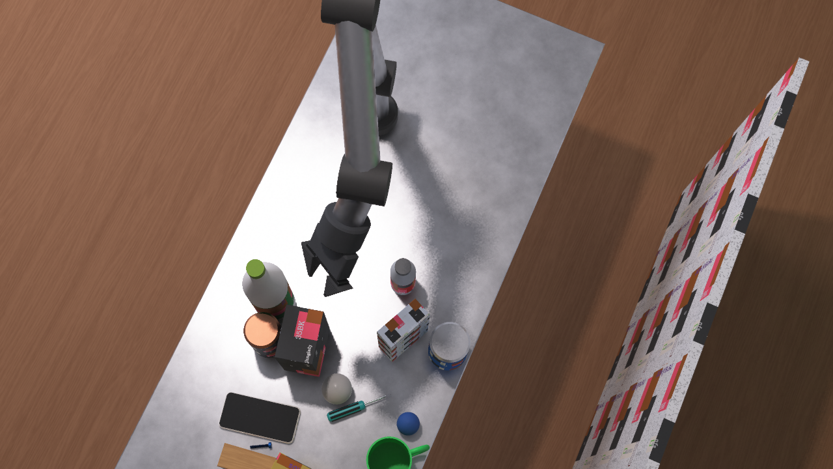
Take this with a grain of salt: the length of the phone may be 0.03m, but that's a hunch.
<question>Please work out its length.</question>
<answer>0.14m</answer>
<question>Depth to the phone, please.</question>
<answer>1.94m</answer>
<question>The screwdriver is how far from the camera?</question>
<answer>1.93m</answer>
